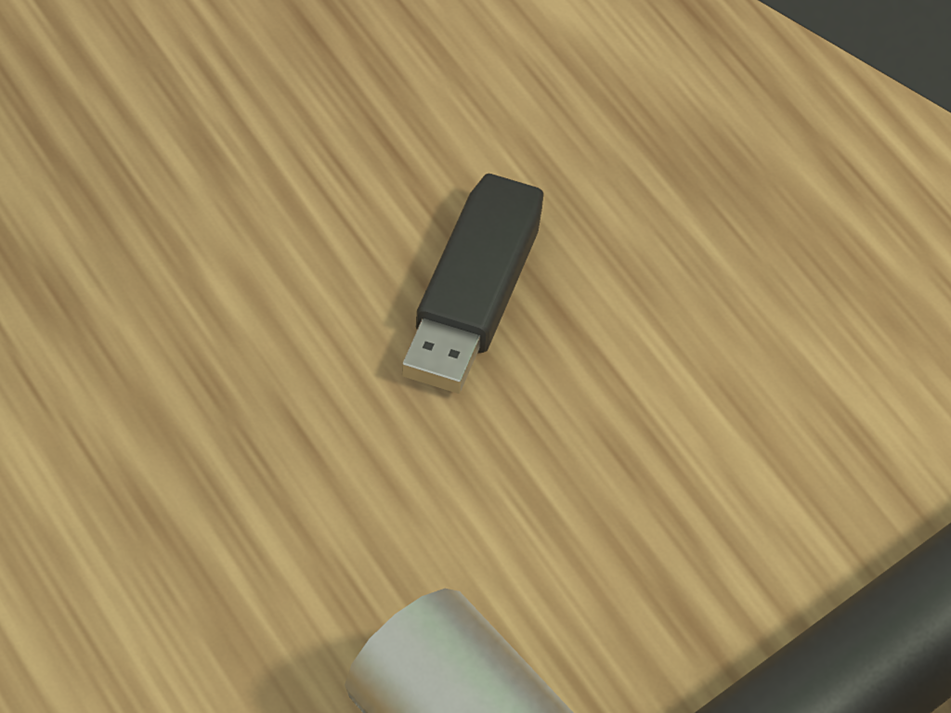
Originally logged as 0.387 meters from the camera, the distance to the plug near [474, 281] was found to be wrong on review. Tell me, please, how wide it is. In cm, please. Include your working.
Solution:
Depth ≈ 54.5 cm
Edges: (437, 267), (509, 298)
Span in the image = √((509 - 437)² + (298 - 267)²) = 78 px
Focal length ≈ 2770 px
True span = depth · span in the image / focal length = 54.5 · 78 / 2770 = 1.5 cm
